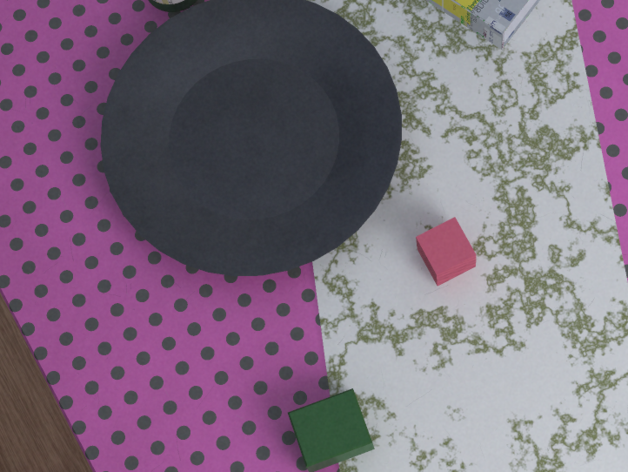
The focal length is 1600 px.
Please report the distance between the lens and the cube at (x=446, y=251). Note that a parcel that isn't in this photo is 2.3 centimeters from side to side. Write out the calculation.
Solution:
True size ≈ 3.5 cm
Edge pixels: (424, 263), (467, 240)
Size in pixels = √((467 - 424)² + (263 - 240)²) = 49 px
Depth = focal length · true size / size in pixels = 1600 · 3.5 / 49 = 114.3 cm
